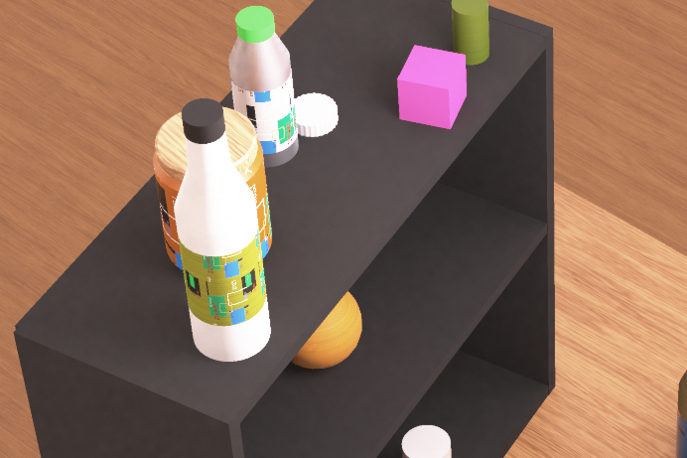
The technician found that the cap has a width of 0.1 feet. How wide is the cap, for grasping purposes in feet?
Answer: 0.1 feet
